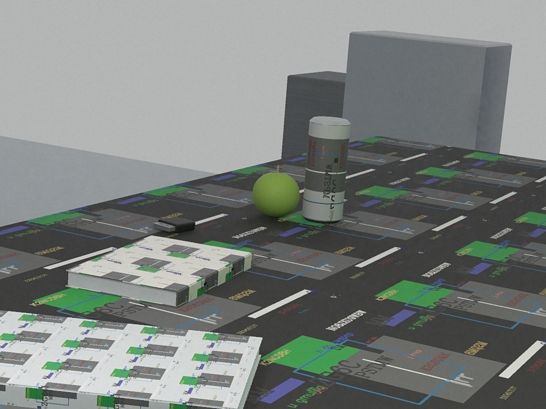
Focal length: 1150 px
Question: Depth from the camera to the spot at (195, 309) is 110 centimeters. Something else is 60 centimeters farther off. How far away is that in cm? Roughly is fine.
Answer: That comes to 170 centimeters.

